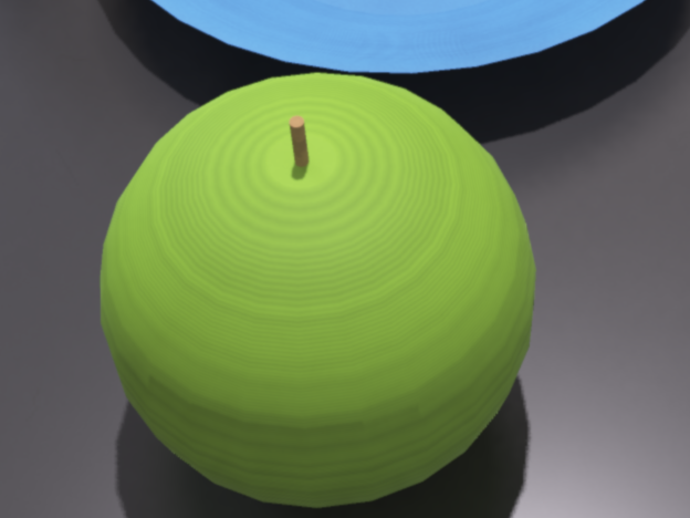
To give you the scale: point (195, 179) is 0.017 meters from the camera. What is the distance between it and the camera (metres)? That 0.017 meters doesn't fit this picture. I'd estimate 0.263 meters.
